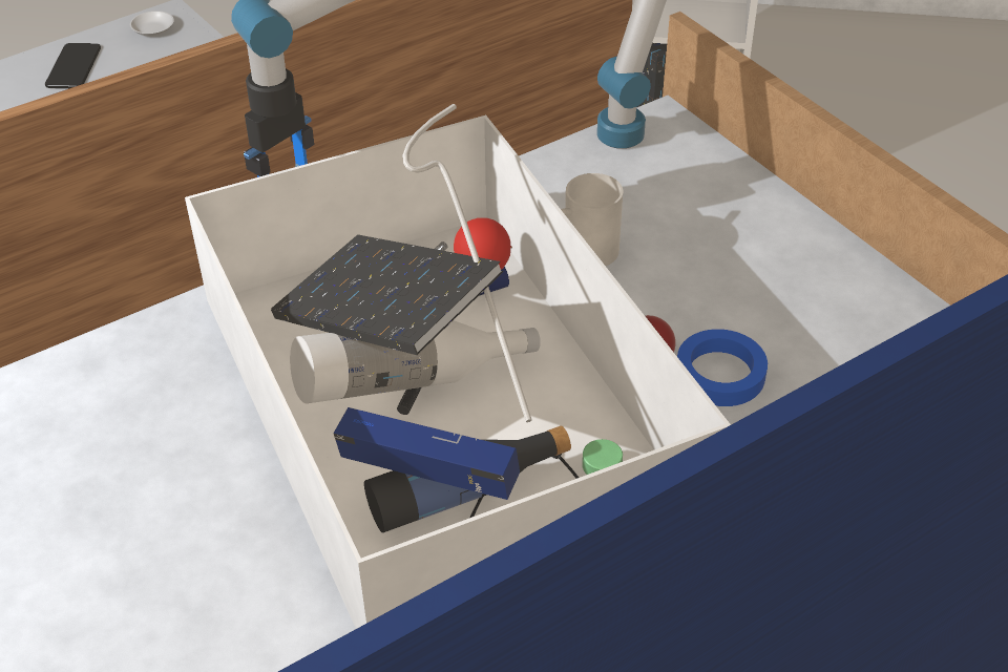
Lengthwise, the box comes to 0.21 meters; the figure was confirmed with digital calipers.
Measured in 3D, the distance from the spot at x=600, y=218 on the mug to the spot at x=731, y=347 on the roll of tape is 0.24 meters.
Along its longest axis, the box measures 0.21 meters.
